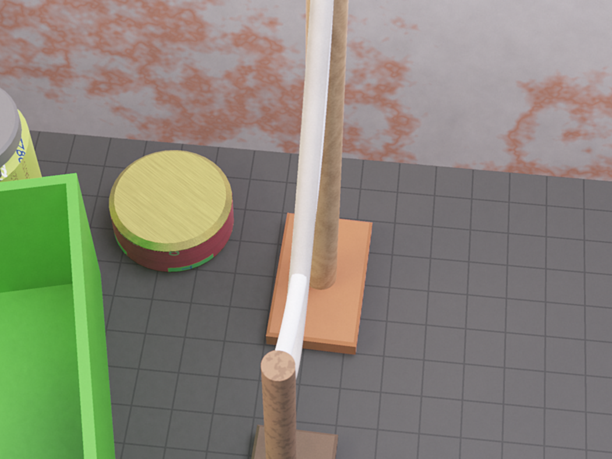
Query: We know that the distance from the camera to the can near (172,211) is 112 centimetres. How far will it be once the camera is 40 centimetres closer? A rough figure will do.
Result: That comes to 72 centimetres.
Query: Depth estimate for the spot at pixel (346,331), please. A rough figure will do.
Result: Depth: 109 centimetres.
